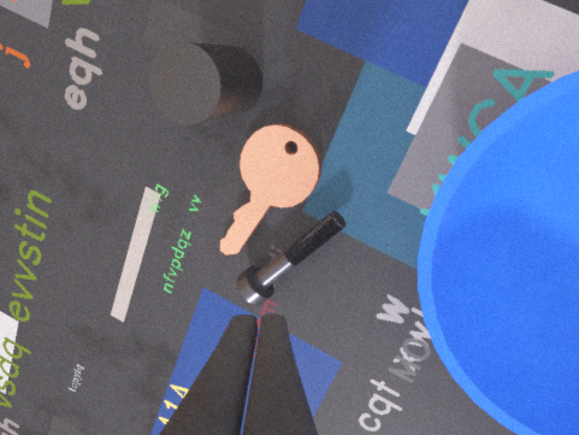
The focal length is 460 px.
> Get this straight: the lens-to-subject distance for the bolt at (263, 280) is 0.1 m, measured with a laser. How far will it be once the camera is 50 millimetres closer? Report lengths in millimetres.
50 millimetres
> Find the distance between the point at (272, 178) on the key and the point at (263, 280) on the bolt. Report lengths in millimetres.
about 22 millimetres
